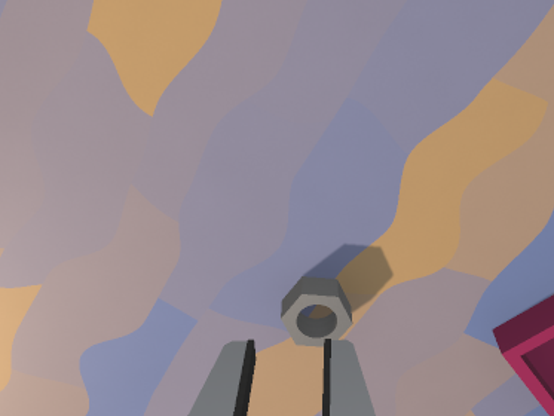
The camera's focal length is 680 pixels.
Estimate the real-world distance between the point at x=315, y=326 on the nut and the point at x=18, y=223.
About 0.095 meters.
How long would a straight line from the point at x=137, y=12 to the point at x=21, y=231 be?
About 0.076 meters apart.
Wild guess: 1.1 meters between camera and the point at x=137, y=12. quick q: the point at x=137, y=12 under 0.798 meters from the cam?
yes
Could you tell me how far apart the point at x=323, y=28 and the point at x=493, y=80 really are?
0.049 meters
